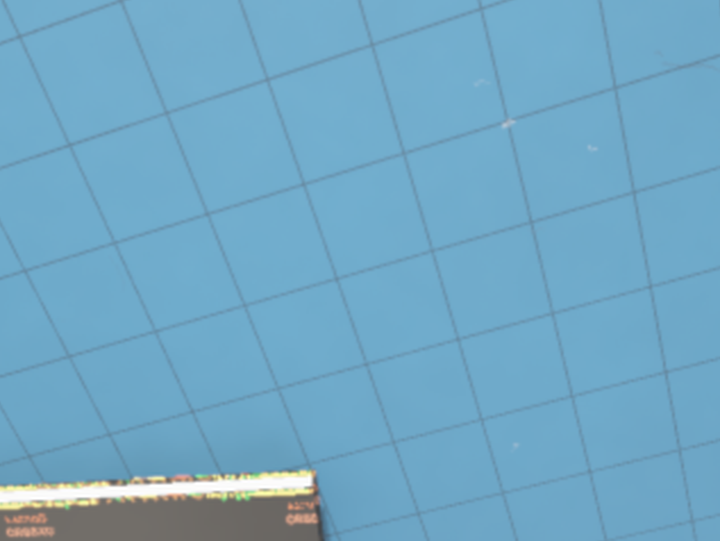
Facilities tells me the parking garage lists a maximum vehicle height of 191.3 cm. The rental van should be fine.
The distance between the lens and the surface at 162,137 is 20.7 cm.
